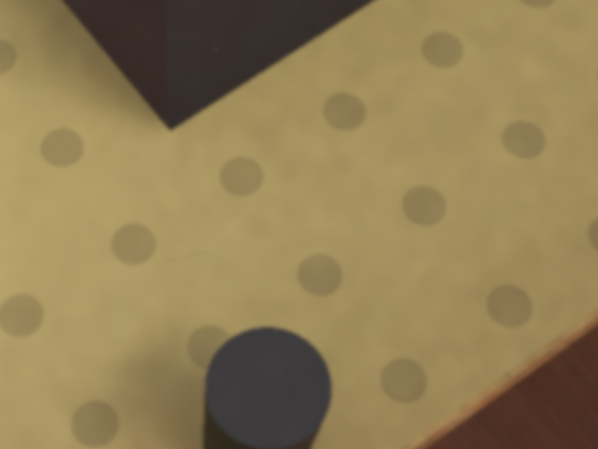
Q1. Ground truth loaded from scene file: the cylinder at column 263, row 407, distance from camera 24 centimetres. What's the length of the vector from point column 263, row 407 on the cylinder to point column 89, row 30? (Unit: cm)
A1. 15 centimetres

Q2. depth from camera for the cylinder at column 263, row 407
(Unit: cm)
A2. 24 centimetres

